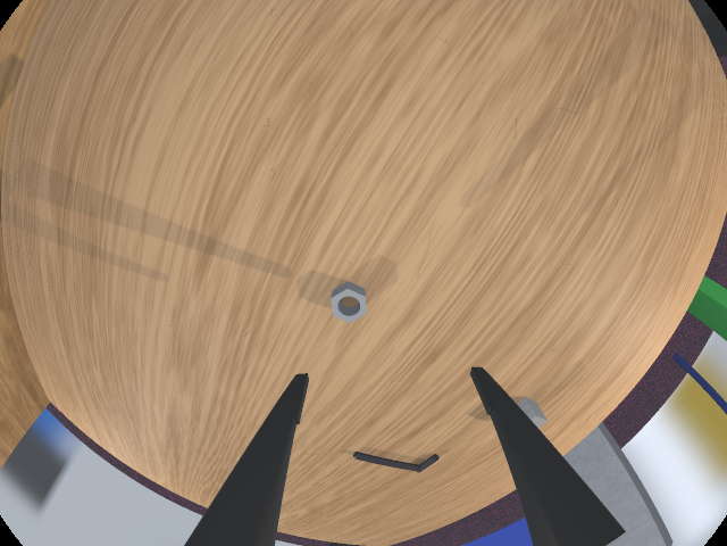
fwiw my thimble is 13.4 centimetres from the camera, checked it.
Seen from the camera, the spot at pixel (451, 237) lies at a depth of 14.7 centimetres.
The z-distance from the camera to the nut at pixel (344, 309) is 15.9 centimetres.
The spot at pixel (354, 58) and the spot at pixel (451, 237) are 11.1 centimetres apart.
